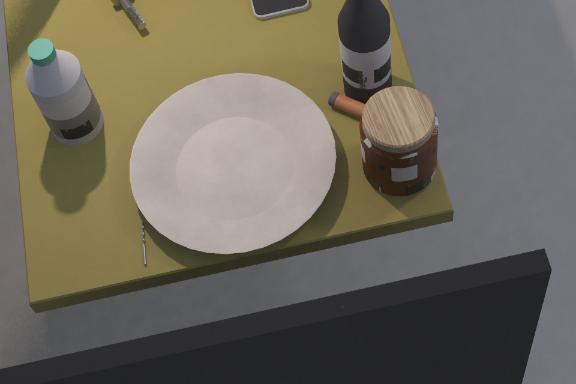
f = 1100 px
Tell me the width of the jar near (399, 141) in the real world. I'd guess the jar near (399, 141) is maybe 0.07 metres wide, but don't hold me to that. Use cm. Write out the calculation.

Depth ≈ 123.2 cm
Endpoints: (360, 141), (437, 141)
Span in pixels = 437 - 360 = 77 px
Real span = depth × span in pixels / focal length = 123.2 × 77 / 1100 = 8.6 cm
